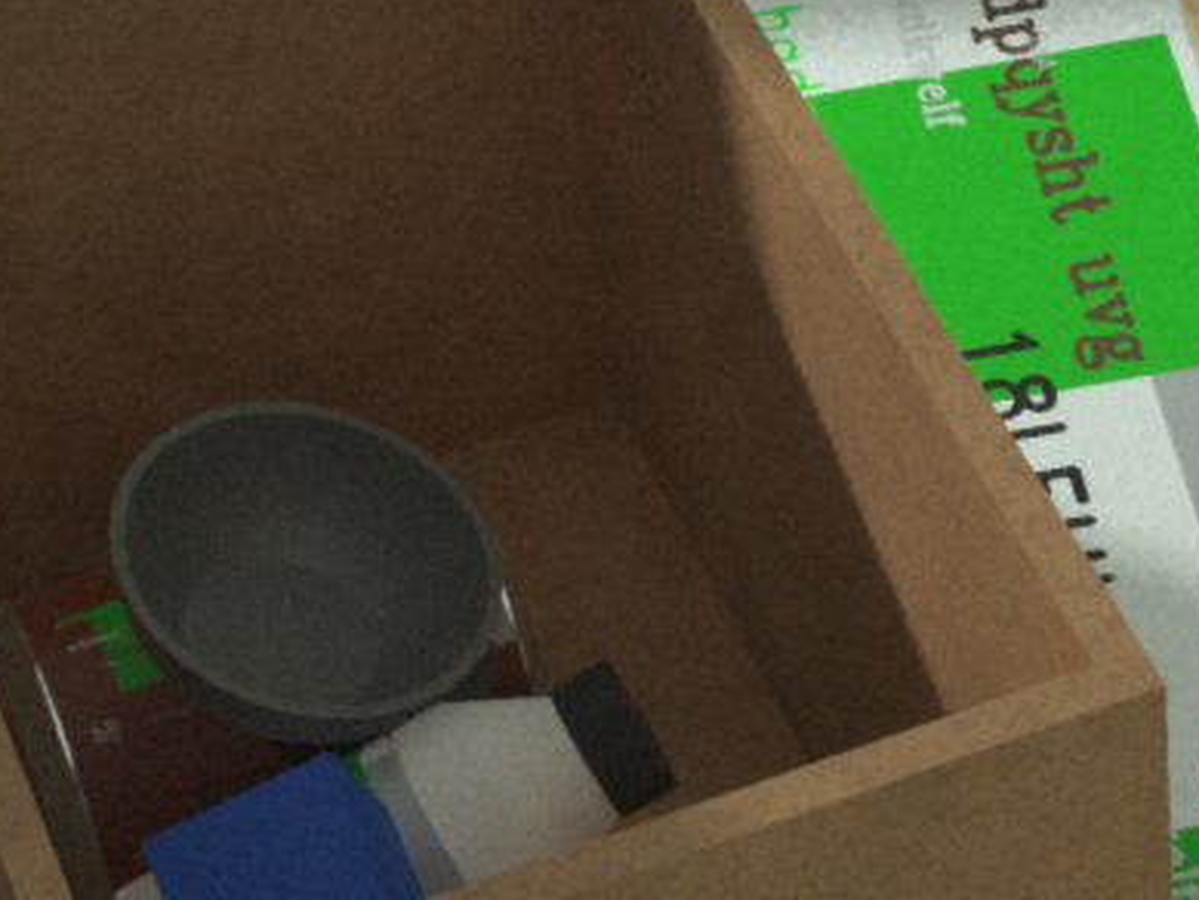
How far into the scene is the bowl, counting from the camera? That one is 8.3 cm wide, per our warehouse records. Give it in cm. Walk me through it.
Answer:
True span ~ 8.3 cm, as given
Endpoints: (115, 571), (500, 571)
Span in pixels = 500 - 115 = 385 px
Focal length ~ 5300 px
Distance = focal length * true span / span in pixels = 5300 * 8.3 / 385 = 114.3 cm
